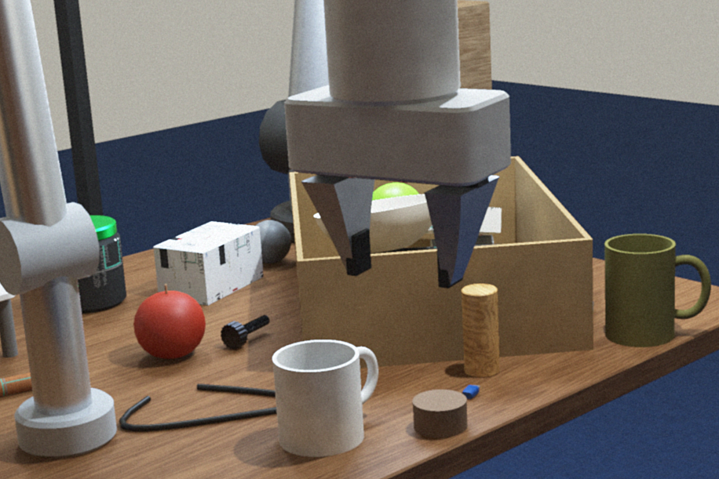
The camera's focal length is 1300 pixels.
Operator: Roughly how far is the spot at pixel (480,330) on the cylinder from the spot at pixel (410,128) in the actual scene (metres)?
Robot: 0.619
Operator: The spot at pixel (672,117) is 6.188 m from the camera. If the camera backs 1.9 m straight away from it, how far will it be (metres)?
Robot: 8.088
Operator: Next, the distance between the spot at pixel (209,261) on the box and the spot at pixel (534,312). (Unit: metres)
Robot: 0.432
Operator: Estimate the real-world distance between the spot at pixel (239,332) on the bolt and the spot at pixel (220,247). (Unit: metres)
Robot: 0.201
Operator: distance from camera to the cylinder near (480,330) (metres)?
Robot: 1.309
